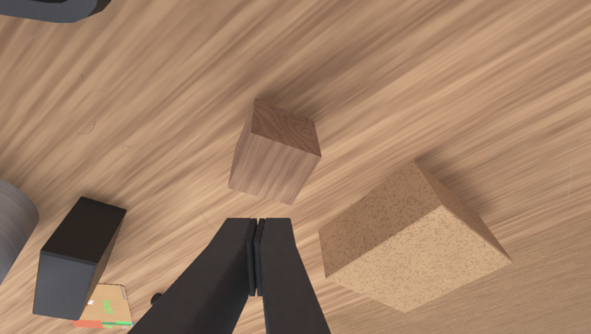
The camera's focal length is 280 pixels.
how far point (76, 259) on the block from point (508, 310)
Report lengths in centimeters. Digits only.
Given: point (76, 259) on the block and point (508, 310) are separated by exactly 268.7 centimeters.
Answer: 268.7
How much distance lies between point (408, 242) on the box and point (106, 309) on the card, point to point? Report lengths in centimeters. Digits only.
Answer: 27.3
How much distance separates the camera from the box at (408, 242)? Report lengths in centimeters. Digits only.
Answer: 15.7
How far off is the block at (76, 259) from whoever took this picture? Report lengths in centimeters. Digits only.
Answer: 14.8
